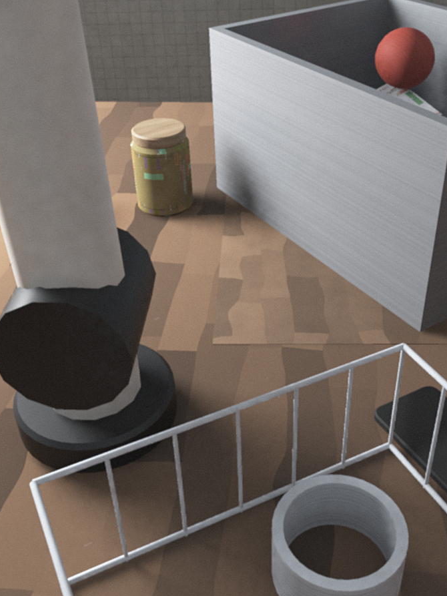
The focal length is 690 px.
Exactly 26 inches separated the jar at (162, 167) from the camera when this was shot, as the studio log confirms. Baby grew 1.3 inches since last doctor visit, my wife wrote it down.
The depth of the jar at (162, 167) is 26 inches.
